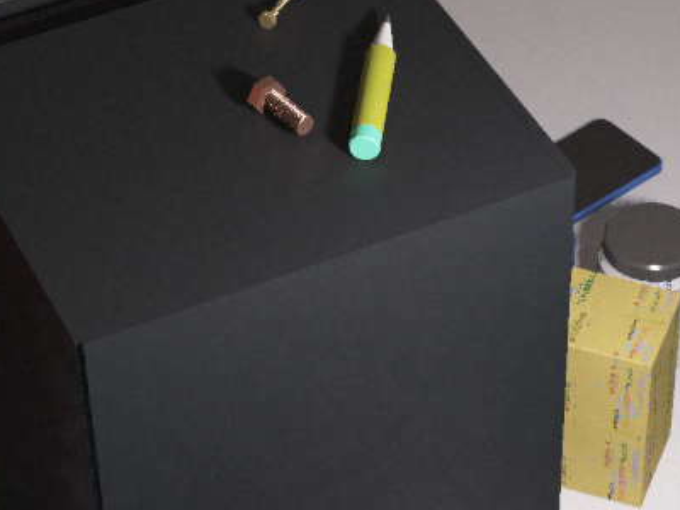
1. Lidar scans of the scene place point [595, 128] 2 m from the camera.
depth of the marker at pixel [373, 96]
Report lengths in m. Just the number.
1.5
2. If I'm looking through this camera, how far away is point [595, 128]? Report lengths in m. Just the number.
2
